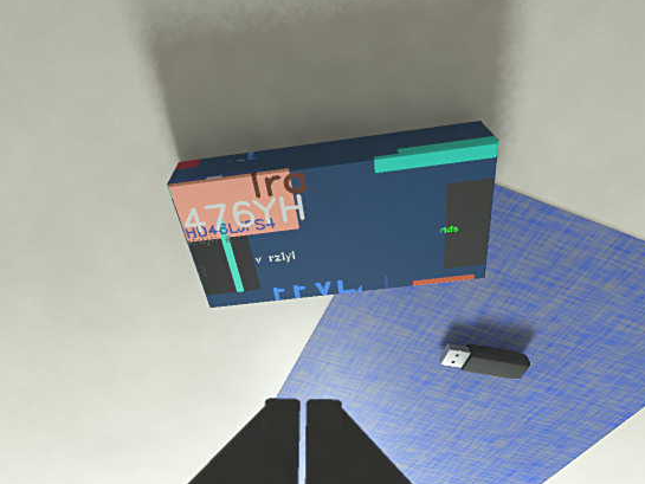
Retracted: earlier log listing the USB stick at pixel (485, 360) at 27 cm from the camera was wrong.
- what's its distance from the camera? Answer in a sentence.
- It's 24.2 cm away.
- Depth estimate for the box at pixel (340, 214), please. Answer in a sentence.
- I'd say 17.2 cm.
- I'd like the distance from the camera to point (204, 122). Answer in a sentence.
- Point (204, 122) sits about 17.1 cm away.
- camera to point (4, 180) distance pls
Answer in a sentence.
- Its depth is about 18.1 cm.
